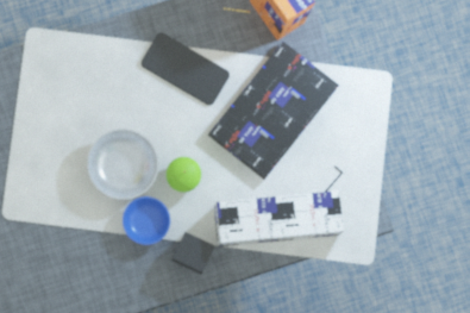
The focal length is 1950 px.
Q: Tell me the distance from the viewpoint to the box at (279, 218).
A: ~3.45 m
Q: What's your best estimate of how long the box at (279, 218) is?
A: ~0.22 m
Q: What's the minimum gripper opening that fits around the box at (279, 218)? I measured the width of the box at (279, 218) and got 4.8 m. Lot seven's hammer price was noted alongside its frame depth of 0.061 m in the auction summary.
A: 4.8 m can't be right. It looks like about 0.08 m.
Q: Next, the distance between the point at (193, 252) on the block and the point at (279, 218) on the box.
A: ~0.16 m
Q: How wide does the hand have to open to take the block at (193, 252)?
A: ~0.05 m
